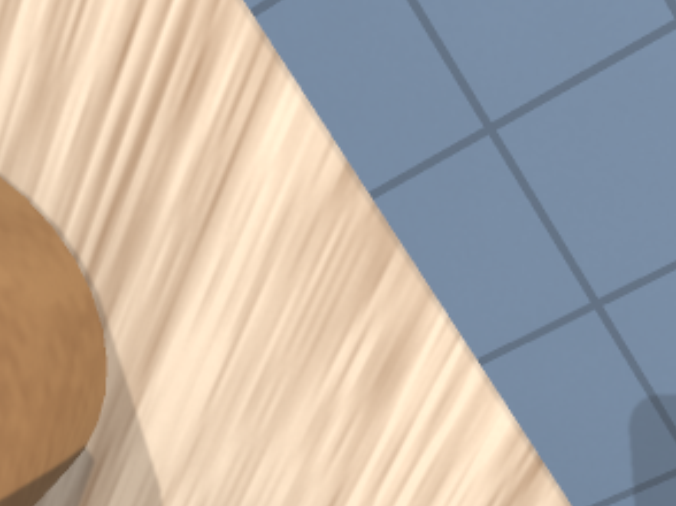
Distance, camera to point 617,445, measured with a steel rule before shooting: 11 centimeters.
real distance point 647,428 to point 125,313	4.9 centimeters
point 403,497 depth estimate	11.9 centimeters
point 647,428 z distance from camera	10.9 centimeters
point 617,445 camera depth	11 centimeters
